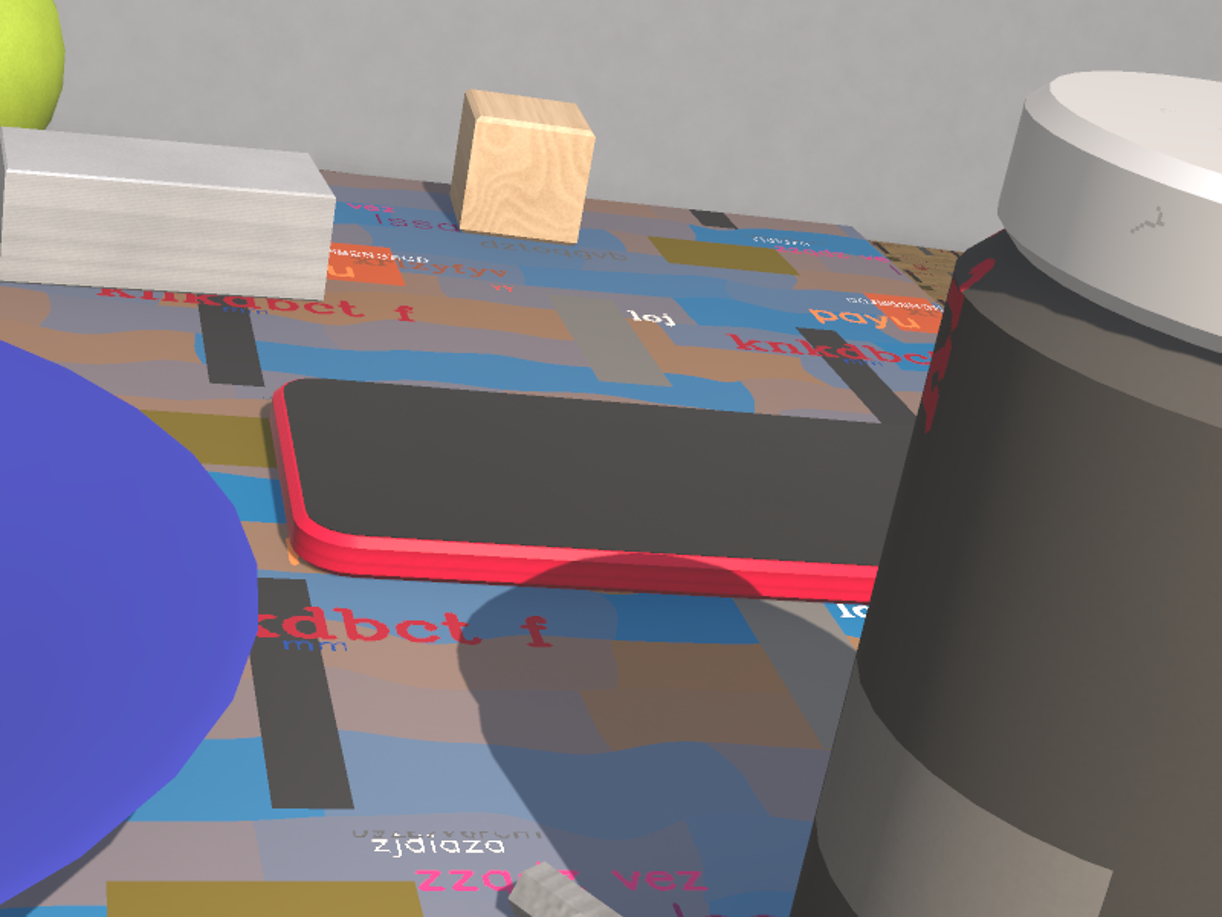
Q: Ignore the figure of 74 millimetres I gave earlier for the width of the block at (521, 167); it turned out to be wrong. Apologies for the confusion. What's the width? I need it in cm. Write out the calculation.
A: Distance from the camera: about 54.4 cm
Edges: (456, 159), (588, 177)
Apparent size = sqrt((588 - 456)^2 + (177 - 159)^2) = 133 px
Focal length: about 1950 px
Actual size = distance from the camera * apparent size / focal length = 54.4 * 133 / 1950 = 3.7 cm
